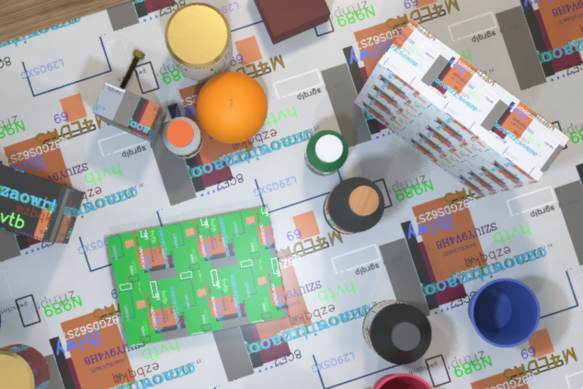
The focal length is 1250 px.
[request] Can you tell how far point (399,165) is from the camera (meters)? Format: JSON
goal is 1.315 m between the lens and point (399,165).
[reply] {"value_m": 1.504}
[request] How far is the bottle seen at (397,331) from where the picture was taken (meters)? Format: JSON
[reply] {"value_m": 1.336}
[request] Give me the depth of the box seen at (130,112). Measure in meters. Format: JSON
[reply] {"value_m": 1.399}
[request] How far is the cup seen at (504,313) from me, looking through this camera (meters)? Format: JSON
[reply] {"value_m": 1.495}
